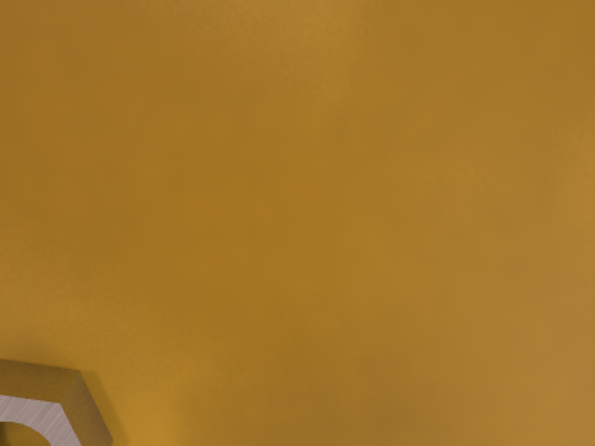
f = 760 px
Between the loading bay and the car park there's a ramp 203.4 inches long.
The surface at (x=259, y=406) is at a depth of 6.7 inches.
